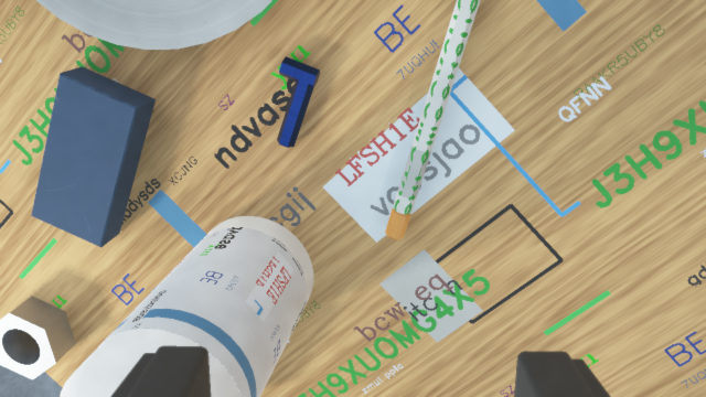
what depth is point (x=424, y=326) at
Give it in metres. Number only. 0.343
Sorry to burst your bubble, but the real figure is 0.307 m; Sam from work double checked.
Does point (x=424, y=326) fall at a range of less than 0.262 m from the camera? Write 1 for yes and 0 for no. 0
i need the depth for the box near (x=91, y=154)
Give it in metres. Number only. 0.286
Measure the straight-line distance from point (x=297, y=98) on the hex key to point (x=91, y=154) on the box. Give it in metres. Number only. 0.096
